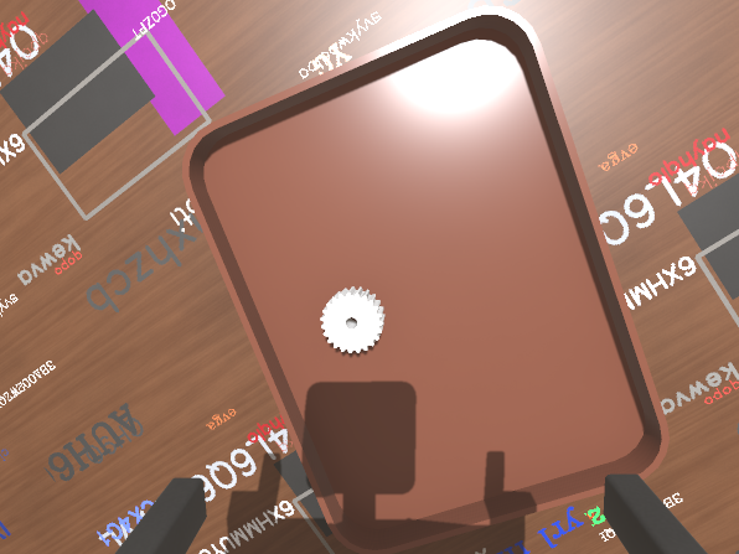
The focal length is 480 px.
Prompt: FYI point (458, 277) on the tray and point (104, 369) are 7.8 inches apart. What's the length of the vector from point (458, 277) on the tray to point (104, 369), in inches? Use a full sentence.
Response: In the real scene, point (458, 277) on the tray and point (104, 369) are separated by 7.8 inches, point to point.

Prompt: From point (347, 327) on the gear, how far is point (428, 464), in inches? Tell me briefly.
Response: Straight-line distance, point (347, 327) on the gear to point (428, 464): 3.5 inches.

